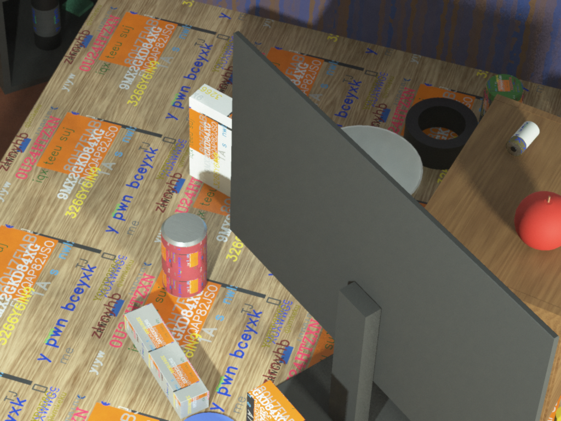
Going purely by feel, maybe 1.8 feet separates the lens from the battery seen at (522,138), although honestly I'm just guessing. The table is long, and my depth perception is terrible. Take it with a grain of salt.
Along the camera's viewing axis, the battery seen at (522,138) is 8.2 feet out.
